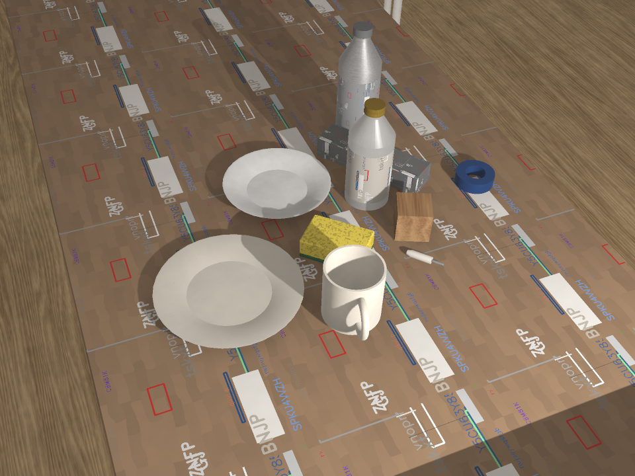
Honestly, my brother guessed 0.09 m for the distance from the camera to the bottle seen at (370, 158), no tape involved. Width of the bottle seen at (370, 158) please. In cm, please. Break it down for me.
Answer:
Distance from the camera ≈ 107.7 cm
Edge pixels: (347, 152), (393, 156)
Size in pixels = √((393 - 347)² + (156 - 152)²) = 46 px
Focal length ≈ 740 px
Actual size = distance from the camera × size in pixels / focal length = 107.7 × 46 / 740 = 6.7 cm
